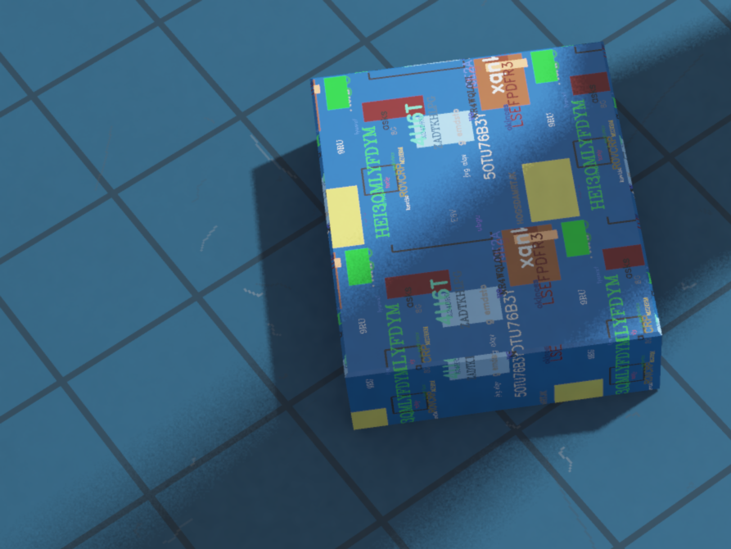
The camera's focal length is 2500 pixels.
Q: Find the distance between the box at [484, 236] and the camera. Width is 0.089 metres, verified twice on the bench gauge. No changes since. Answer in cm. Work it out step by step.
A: True size ≈ 8.9 cm (your figure)
Edges: (331, 254), (637, 215)
Size in the image = √((637 - 331)² + (254 - 215)²) = 308 px
Distance = focal length × true size / size in the image = 2500 × 8.9 / 308 = 72.2 cm
